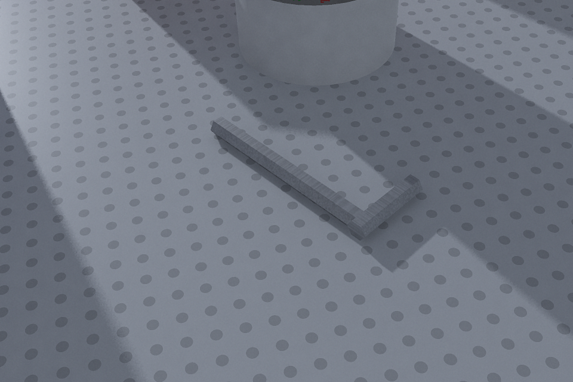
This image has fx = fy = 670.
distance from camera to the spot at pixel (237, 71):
12 inches
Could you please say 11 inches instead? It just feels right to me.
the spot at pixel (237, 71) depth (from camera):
12 inches
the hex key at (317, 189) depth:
10 inches
